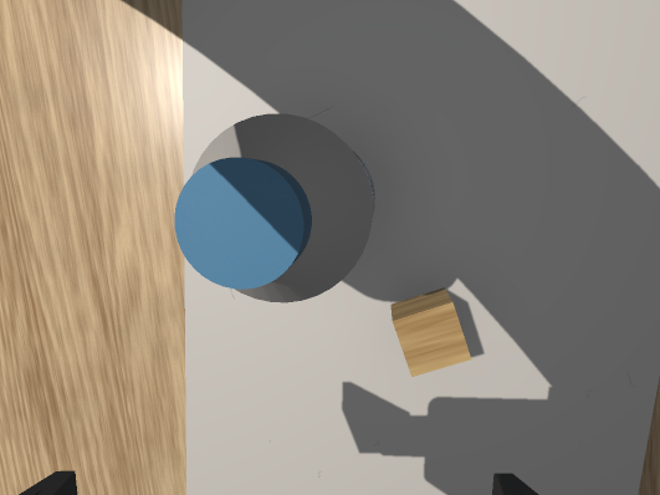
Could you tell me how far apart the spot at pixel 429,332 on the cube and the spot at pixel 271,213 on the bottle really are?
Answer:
Roughly 13.7 centimeters
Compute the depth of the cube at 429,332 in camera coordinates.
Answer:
Roughly 21.9 centimeters
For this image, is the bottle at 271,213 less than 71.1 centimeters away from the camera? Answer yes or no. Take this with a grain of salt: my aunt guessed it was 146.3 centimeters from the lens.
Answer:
Yes
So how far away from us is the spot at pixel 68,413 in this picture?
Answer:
Roughly 28.1 centimeters
